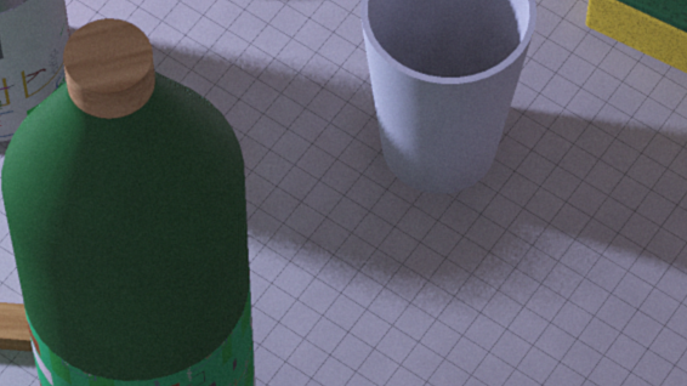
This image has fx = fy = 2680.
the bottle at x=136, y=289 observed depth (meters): 0.95
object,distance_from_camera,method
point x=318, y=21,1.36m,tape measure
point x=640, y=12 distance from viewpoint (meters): 1.324
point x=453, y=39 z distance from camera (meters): 1.295
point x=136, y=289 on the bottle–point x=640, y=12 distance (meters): 0.407
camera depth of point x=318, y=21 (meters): 1.36
